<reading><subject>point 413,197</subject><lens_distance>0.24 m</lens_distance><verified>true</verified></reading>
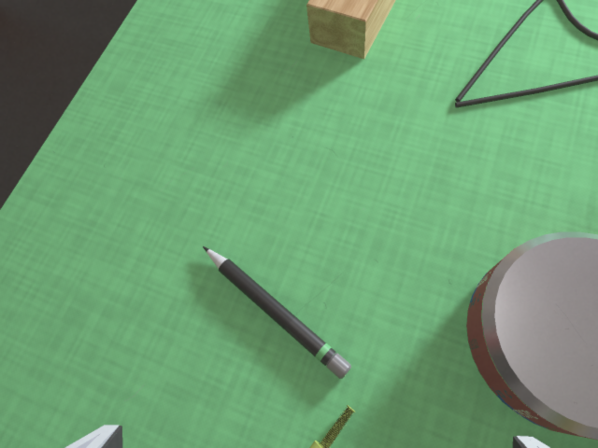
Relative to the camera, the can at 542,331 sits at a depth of 0.18 m.
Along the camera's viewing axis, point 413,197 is 0.24 m out.
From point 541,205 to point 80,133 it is 0.28 m.
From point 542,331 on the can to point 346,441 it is 0.1 m.
